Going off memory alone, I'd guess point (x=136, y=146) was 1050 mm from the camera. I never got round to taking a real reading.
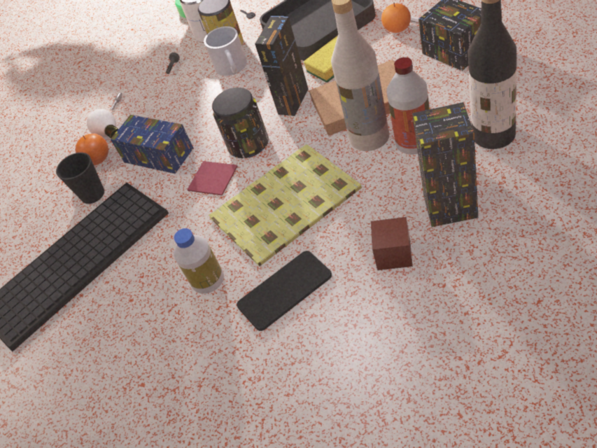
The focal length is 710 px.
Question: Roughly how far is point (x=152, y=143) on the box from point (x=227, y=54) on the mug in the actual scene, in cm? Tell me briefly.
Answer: About 27.2 centimetres.

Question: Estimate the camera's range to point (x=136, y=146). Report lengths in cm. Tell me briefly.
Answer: Approximately 137.3 centimetres.

